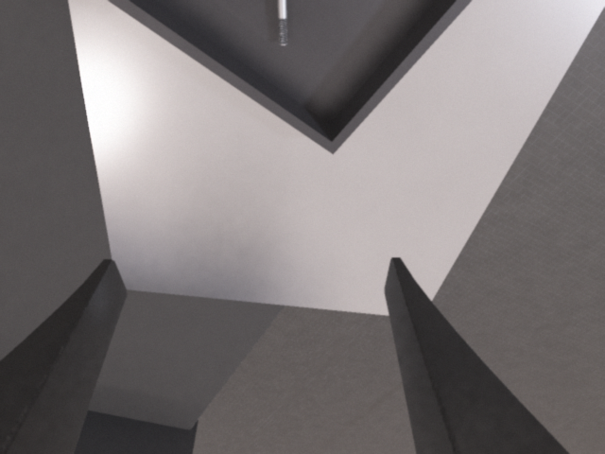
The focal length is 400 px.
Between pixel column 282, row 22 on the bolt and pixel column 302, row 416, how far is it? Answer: 2536 mm
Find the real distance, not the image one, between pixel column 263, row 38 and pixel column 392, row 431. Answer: 2814 mm
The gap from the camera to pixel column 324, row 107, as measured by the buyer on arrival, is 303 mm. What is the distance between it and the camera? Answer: 303 mm
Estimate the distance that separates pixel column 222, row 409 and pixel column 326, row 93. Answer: 2337 mm
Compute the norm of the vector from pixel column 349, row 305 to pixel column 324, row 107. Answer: 239 mm
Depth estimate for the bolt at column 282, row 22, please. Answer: 258 mm
